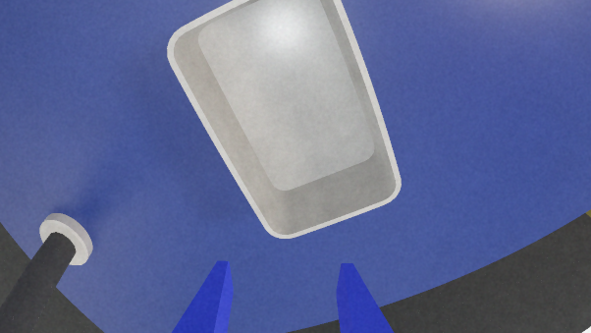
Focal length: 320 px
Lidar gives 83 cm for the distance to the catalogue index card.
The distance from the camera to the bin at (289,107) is 32 cm.
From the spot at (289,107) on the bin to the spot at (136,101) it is 16 cm.
